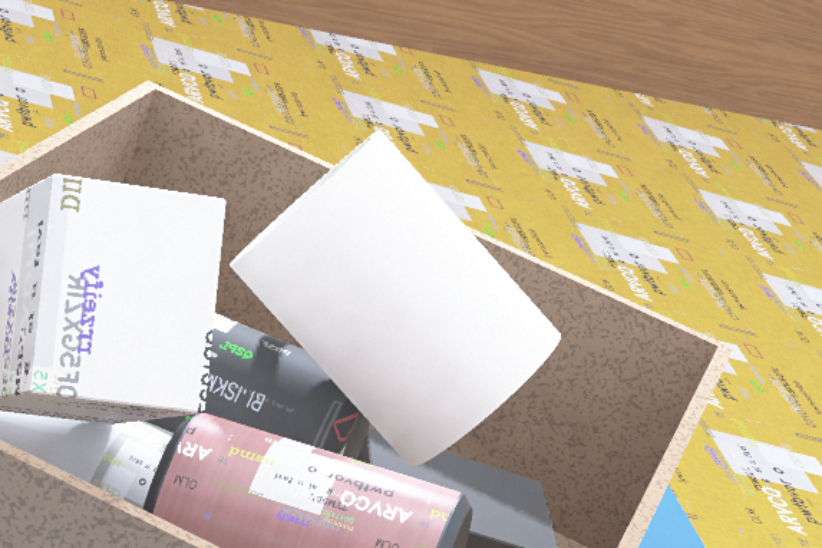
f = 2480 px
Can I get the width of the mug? 78 millimetres
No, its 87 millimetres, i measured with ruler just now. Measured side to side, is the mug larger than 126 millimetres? Nope
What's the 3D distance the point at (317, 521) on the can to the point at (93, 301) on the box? 124 millimetres
